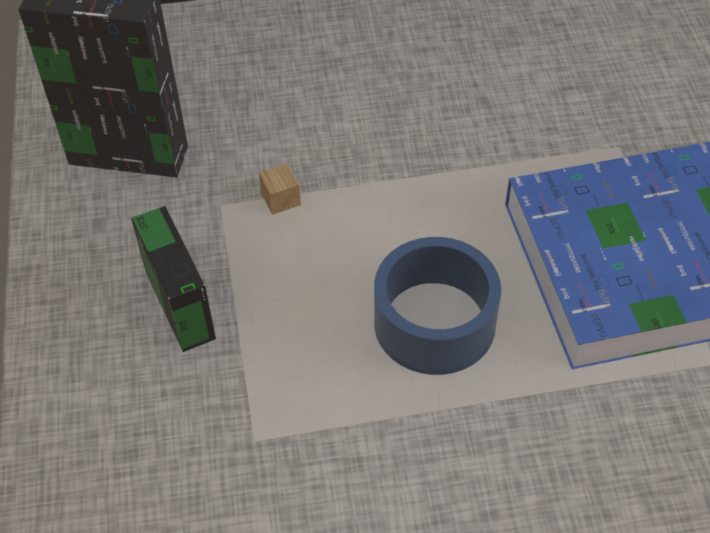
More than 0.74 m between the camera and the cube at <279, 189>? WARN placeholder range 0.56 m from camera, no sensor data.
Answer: Yes.
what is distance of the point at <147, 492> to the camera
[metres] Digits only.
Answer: 0.77
